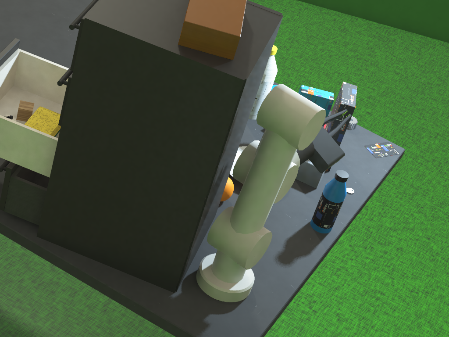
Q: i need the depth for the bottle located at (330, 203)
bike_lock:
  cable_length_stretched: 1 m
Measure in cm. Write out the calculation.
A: Real span ≈ 5.2 cm
Edges: (320, 196), (341, 205)
Span in the image = √((341 − 320)² + (205 − 196)²) = 23 px
Focal length ≈ 1130 px
Depth = focal length × real span / span in the image = 1130 × 5.2 / 23 = 255.5 cm
